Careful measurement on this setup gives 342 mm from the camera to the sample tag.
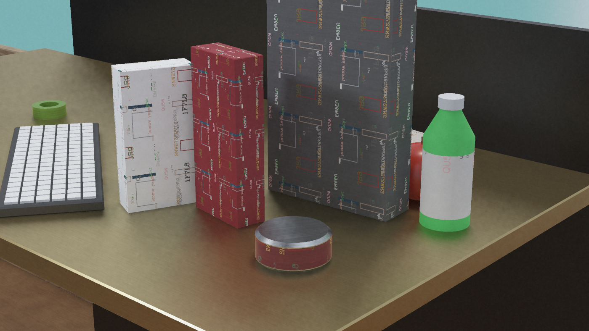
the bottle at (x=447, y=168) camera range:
1105 mm.
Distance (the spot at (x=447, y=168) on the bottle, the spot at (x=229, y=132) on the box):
257 mm.
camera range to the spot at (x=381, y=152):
1135 mm.
